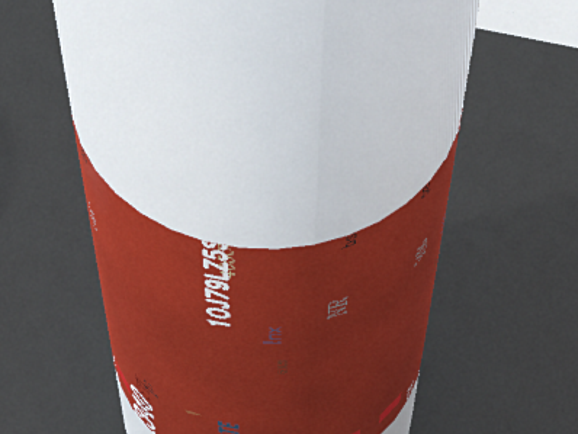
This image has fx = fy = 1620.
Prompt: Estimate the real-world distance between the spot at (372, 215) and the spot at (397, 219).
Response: 11 millimeters

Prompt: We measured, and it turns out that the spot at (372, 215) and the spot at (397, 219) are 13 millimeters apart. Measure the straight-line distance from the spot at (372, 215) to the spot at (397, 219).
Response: 13 millimeters

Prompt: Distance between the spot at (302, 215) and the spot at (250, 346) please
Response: 68 millimeters

